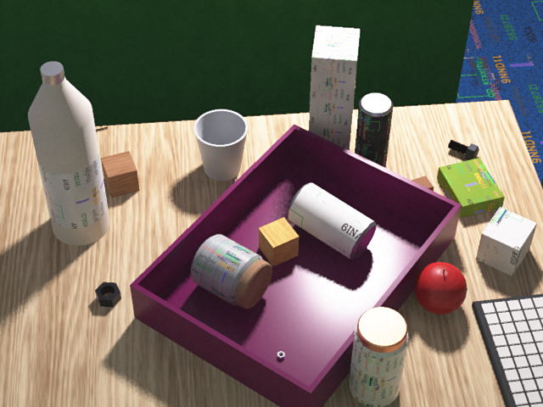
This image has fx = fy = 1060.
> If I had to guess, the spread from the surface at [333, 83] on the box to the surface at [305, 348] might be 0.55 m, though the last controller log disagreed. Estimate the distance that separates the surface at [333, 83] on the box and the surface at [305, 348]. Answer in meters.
0.41 m
